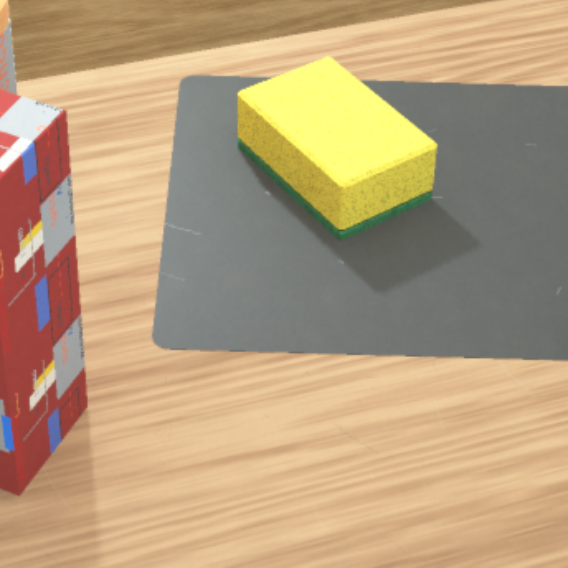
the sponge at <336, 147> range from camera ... 32.3in
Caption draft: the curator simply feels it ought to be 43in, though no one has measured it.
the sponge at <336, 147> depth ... 32.3in
